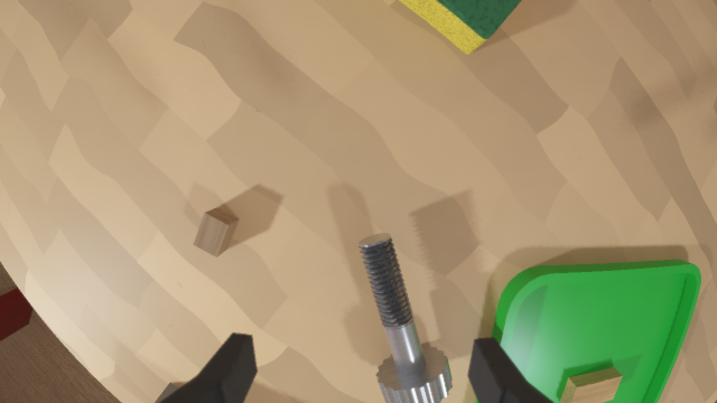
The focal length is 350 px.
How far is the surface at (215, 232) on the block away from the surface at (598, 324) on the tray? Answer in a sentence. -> The straight-line distance between the surface at (215, 232) on the block and the surface at (598, 324) on the tray is 29.7 centimeters.
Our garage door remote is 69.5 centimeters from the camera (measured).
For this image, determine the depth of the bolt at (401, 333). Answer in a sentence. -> The bolt at (401, 333) is at a depth of 19.4 centimeters.
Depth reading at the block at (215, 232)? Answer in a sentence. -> The camera sees the block at (215, 232) at a depth of 19.9 centimeters.
